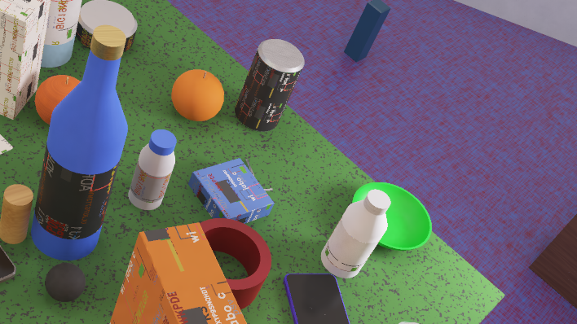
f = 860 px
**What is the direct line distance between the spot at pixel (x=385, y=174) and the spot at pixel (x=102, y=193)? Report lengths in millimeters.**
About 1857 mm

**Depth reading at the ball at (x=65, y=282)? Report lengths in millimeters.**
About 917 mm

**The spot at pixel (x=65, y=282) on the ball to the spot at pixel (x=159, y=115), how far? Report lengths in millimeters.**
About 340 mm

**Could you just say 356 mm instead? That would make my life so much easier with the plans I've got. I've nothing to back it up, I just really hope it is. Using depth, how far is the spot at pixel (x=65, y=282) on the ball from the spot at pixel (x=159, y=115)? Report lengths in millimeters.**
About 340 mm

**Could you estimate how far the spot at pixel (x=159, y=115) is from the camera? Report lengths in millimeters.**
About 1191 mm

